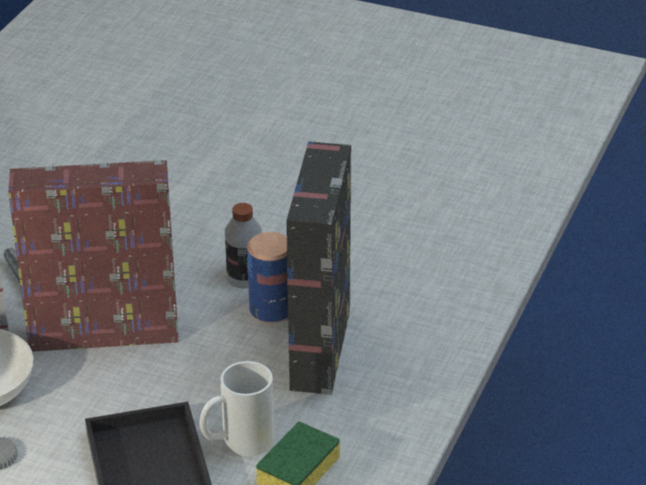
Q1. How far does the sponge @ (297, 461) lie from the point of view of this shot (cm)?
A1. The depth is 242 cm.

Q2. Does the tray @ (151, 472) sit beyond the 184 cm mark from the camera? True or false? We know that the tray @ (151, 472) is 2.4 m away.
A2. True

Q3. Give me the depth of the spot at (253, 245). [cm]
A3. That's 259 cm.

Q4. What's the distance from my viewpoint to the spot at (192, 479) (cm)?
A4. 239 cm from the camera.

